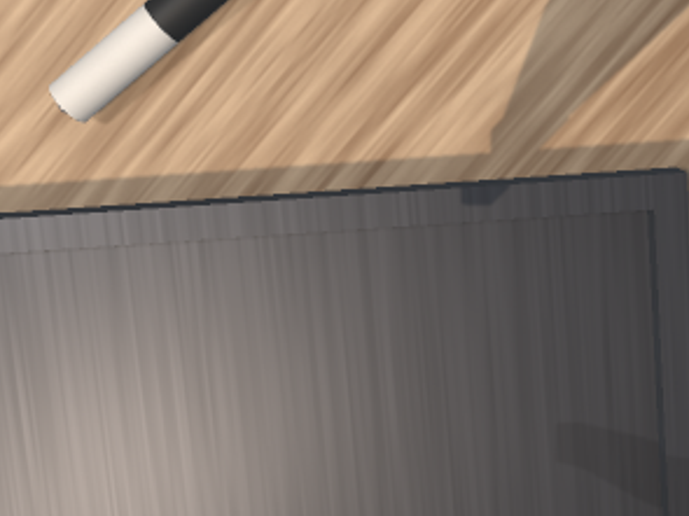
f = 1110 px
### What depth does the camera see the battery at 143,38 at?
approximately 23.8 cm

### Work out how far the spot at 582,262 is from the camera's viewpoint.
approximately 24 cm

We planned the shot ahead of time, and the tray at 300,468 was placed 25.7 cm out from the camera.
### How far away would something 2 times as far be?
51.4 cm

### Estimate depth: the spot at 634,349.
approximately 24.2 cm

